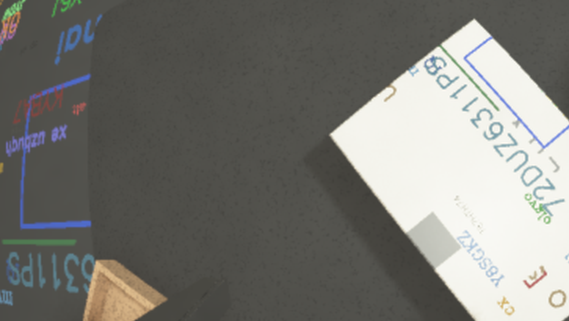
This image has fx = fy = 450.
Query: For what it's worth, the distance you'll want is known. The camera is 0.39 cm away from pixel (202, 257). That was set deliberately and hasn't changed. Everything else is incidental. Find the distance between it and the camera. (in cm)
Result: 0.39 cm can't be right. It looks like about 22.7 cm.
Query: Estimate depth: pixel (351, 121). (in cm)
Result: 18.1 cm from the camera.
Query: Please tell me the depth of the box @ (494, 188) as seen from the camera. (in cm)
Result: Around 15.2 cm.
